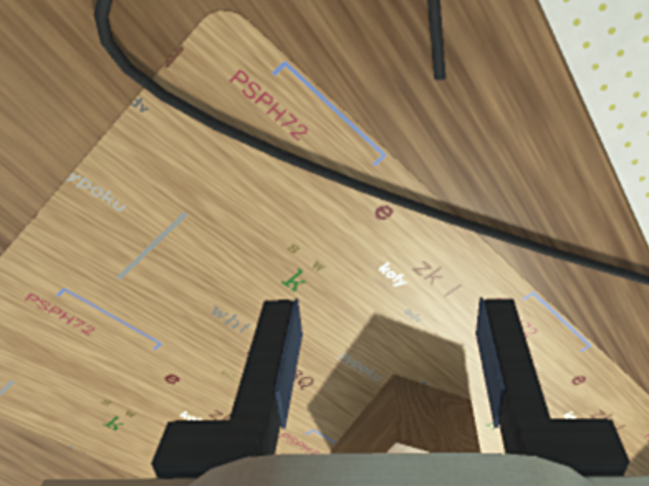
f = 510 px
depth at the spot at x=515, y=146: 22.2 centimeters
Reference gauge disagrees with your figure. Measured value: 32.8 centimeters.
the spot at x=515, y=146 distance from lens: 32.8 centimeters
